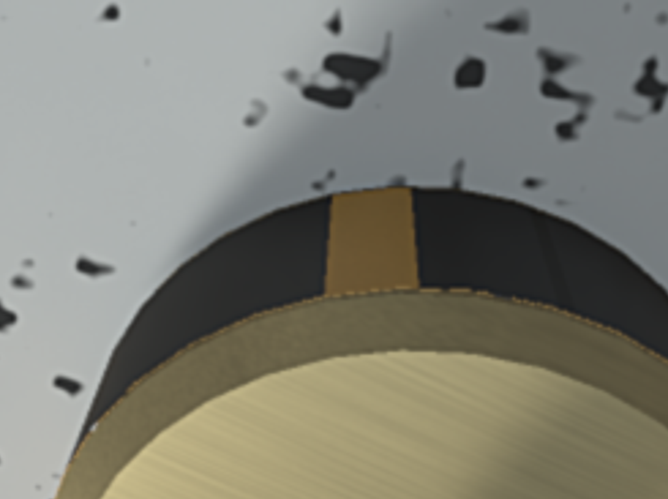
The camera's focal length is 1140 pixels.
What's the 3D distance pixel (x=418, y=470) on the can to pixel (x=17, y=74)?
2.6 inches.
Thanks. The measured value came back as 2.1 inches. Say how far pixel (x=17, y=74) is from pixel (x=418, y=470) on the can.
2.1 inches.
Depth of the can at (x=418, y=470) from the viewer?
3.7 inches.
